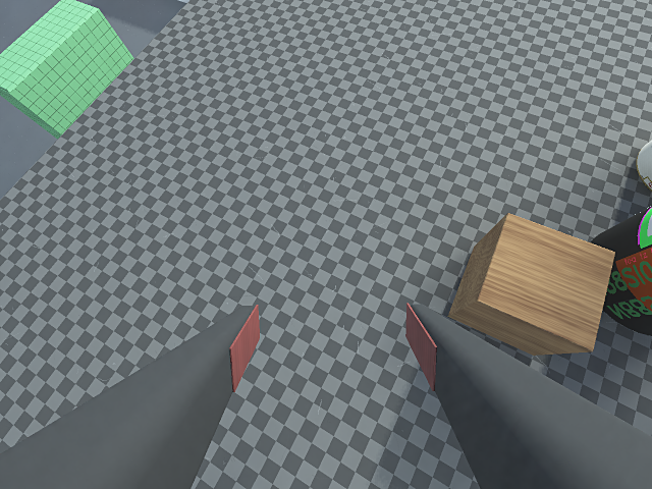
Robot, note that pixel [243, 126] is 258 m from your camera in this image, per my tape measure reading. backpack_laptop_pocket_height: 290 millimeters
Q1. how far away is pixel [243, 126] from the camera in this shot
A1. 258 m can't be right. It looks like about 258 millimeters.

